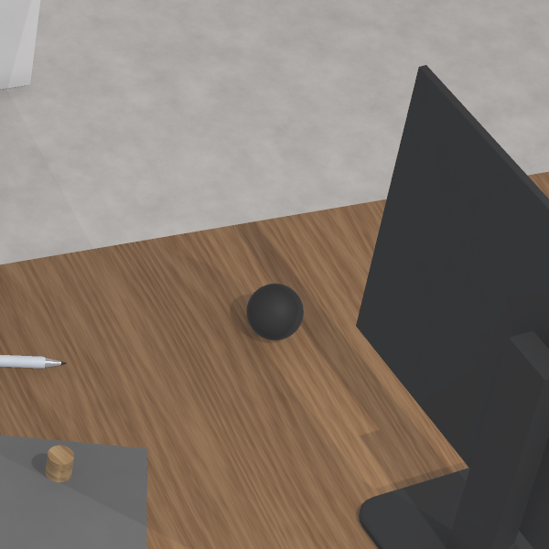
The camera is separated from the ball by 2.68 m.
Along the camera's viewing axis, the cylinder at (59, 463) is 2.53 m out.
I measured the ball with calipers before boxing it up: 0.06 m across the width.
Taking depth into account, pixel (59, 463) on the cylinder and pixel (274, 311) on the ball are 0.32 m apart.
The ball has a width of 0.06 m.
